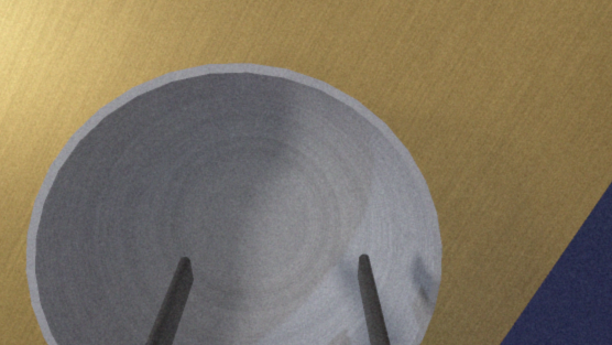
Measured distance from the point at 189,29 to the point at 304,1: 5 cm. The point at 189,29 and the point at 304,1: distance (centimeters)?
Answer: It's 5 cm.
